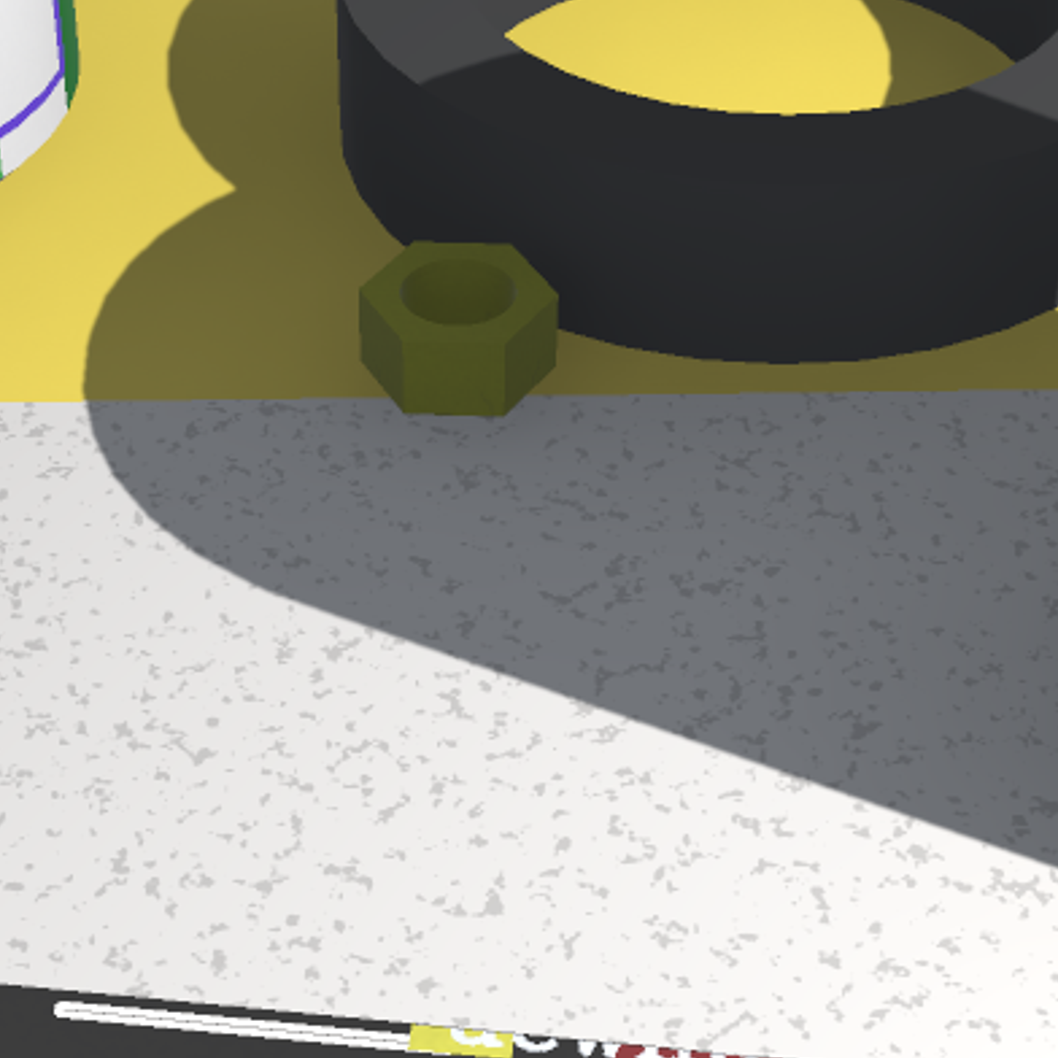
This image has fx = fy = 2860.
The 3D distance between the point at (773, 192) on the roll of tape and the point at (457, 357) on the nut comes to 3.8 cm.
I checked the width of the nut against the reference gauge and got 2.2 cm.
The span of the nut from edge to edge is 2.2 cm.
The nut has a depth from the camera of 31.8 cm.
